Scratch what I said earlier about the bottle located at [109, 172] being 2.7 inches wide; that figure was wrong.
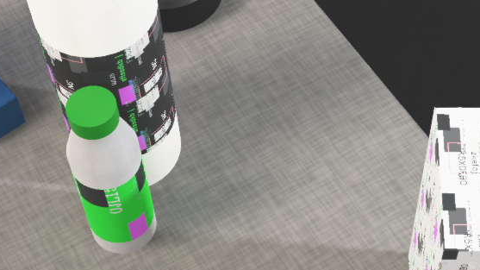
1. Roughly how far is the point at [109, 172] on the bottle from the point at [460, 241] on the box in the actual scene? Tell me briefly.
Looks like 9 inches.
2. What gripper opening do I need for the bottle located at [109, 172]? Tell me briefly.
Looks like 1.7 inches.
